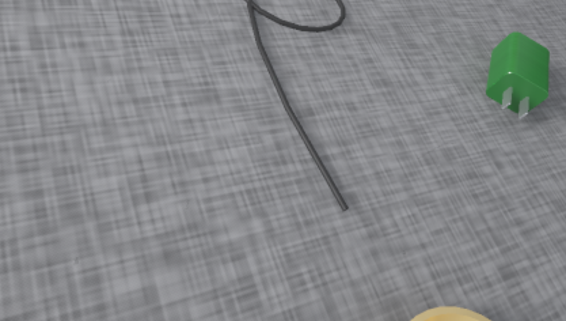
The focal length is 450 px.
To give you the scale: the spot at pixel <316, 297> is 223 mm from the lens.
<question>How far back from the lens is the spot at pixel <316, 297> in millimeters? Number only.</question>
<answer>223</answer>
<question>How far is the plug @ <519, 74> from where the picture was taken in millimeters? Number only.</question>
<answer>329</answer>
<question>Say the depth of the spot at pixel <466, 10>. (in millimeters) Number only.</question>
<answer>404</answer>
